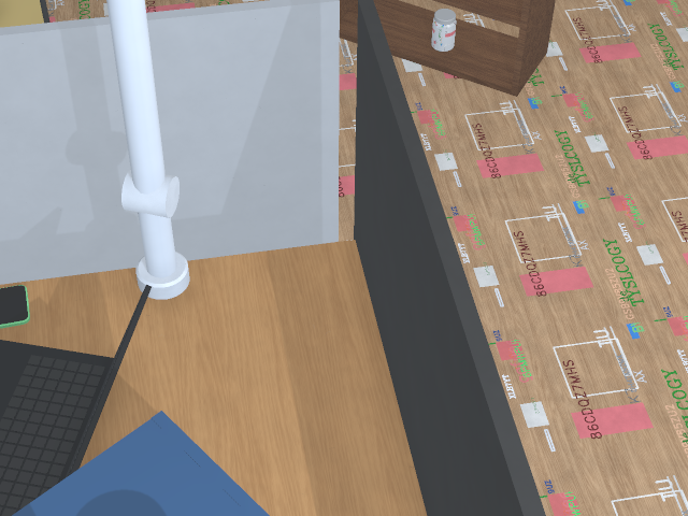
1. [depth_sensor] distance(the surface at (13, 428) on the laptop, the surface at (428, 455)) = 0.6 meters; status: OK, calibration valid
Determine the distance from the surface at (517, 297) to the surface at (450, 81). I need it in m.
0.8 meters
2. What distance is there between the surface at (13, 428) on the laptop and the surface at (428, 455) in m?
0.6 meters
